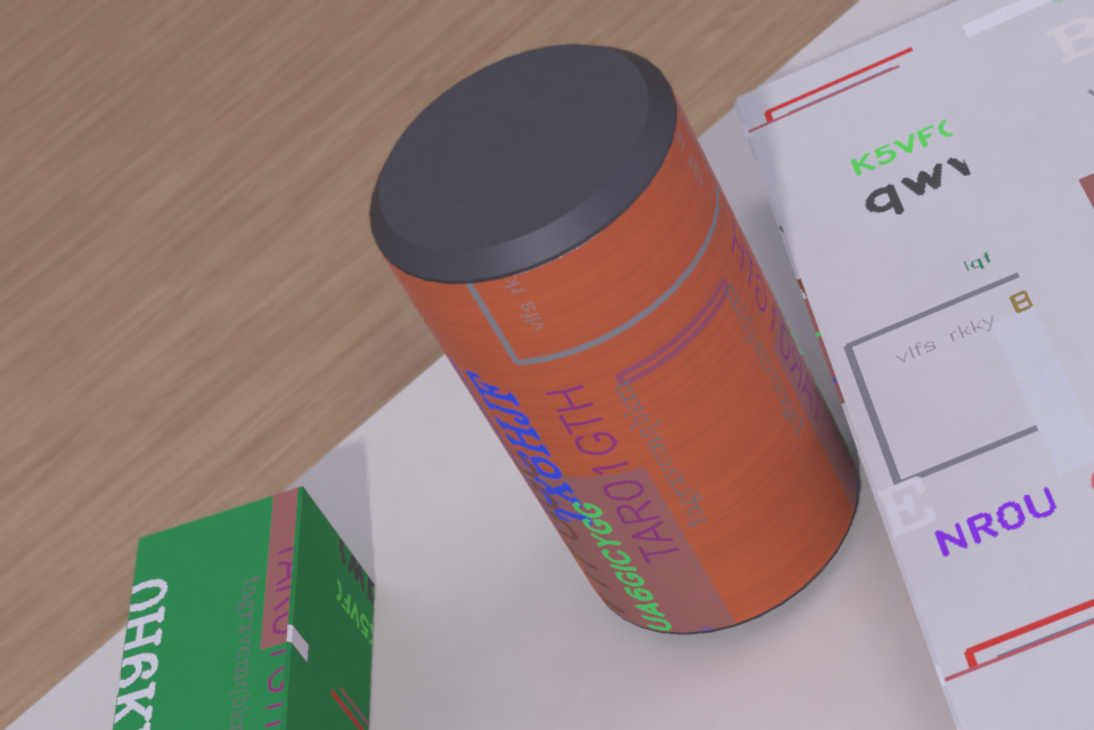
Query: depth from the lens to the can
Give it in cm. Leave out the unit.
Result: 46.4
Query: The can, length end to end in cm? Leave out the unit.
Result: 13.3
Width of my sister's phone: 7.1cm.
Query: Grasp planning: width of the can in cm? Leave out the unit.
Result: 6.4
